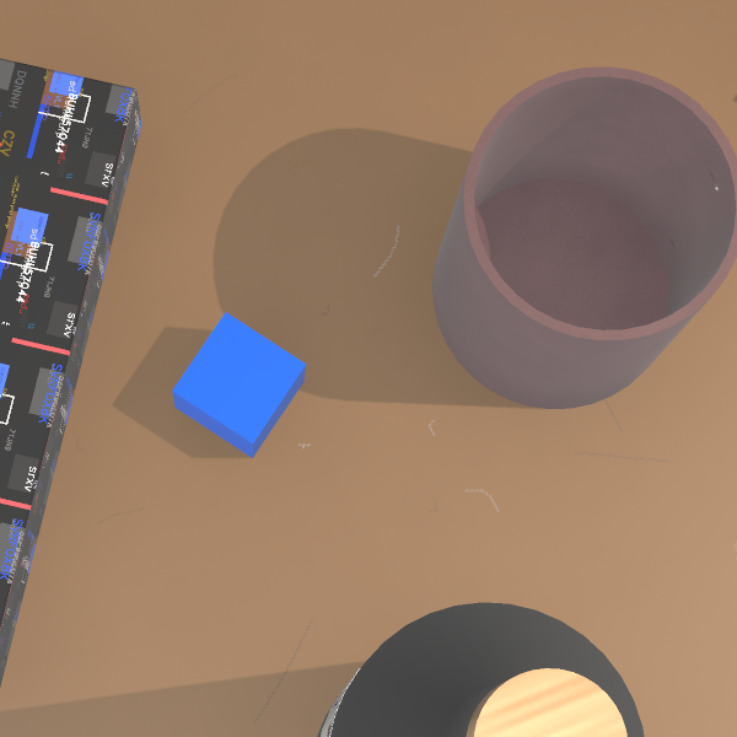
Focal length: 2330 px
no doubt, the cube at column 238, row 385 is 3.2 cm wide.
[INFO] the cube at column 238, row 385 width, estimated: 3.2 cm
